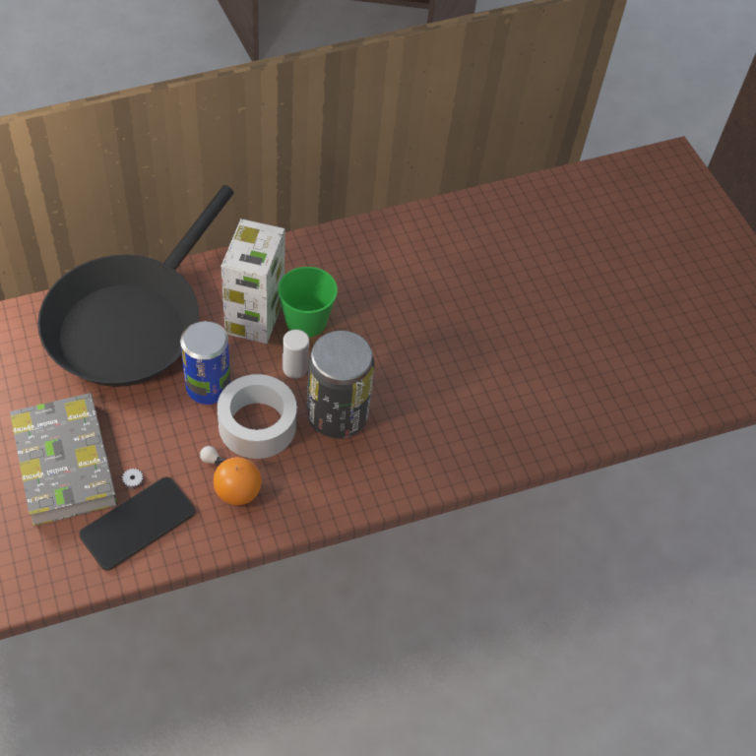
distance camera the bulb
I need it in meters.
1.66 m.
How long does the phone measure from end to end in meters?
0.15 m.
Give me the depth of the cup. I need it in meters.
1.82 m.
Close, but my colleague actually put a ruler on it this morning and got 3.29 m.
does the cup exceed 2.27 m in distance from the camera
Yes.
